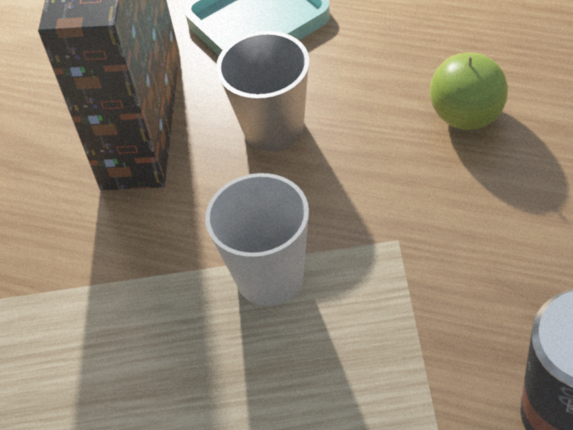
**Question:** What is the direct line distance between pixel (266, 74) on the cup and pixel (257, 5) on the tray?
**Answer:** Around 0.131 m, point to point.

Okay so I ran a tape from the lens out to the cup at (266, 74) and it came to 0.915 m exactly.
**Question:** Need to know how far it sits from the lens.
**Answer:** Using the given value, 0.915 m.

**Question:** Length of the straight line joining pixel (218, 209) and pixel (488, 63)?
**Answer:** It comes to 0.26 m.

